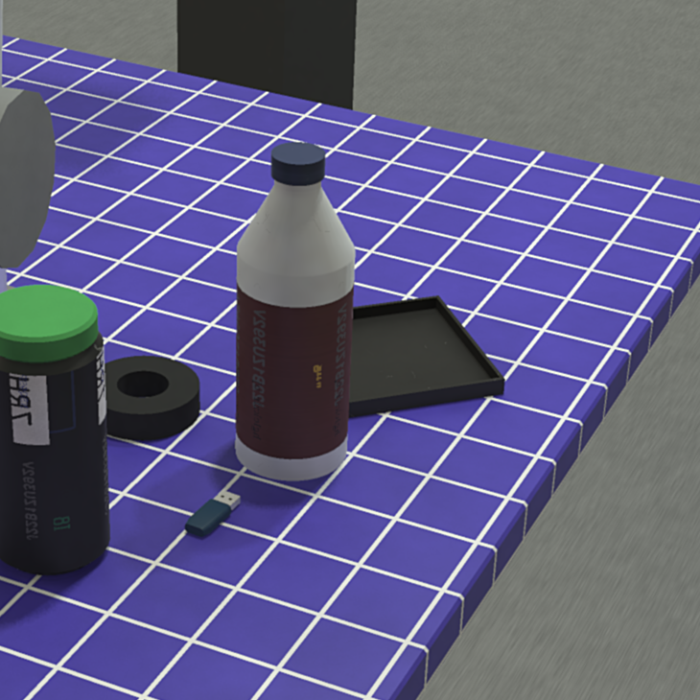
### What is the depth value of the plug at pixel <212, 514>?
107.4 cm

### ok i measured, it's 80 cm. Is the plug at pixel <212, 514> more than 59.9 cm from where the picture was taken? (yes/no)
yes

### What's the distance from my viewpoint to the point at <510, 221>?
106.6 cm

